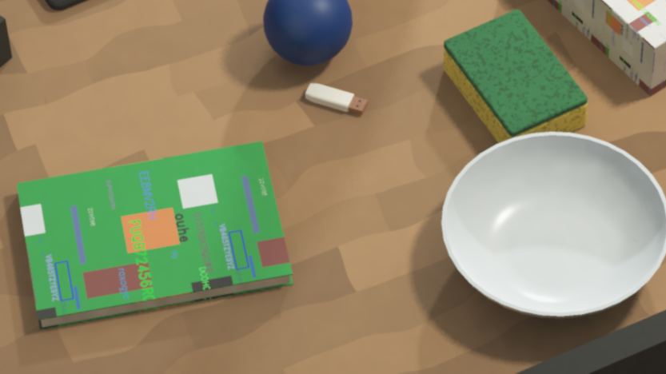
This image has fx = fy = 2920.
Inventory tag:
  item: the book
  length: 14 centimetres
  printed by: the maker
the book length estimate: 14 centimetres
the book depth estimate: 162 centimetres
